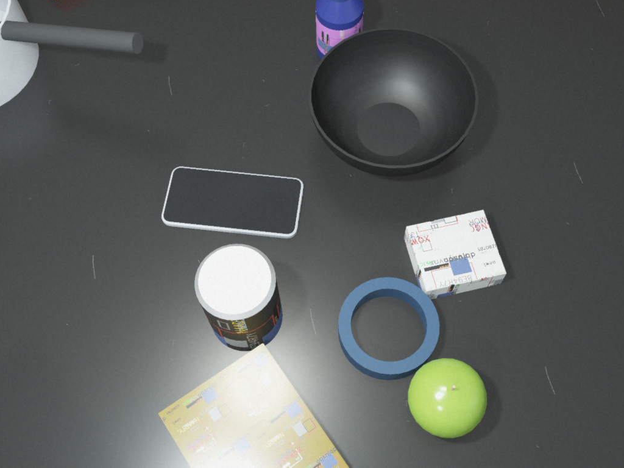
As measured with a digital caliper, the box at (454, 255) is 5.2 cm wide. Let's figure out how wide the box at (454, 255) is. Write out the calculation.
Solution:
True span: about 5.2 cm (from the question)
Answer: 5.2 cm
